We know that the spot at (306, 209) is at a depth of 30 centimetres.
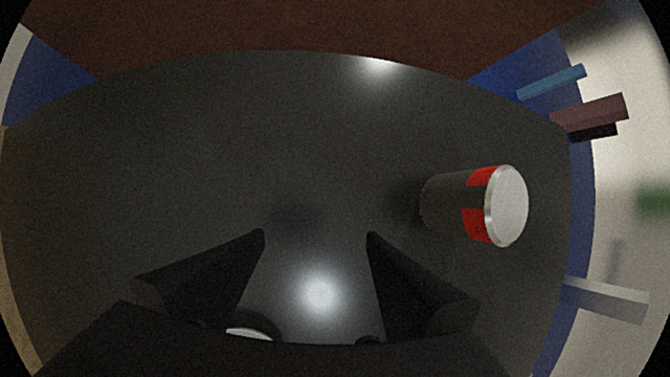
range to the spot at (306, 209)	30 centimetres
